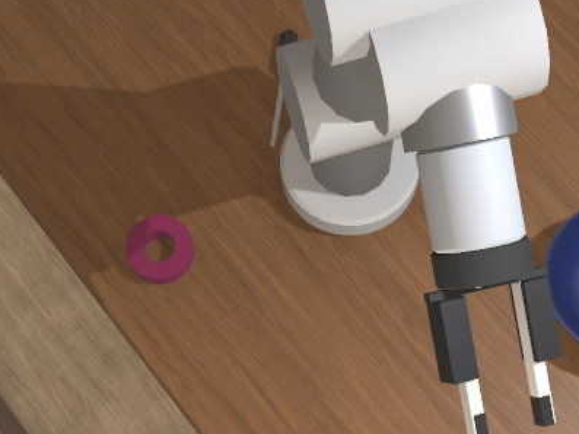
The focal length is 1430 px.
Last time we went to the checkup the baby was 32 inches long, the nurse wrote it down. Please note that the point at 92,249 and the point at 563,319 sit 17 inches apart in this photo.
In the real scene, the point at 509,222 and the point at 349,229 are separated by 16 inches, point to point.
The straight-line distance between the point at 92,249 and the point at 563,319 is 17 inches.
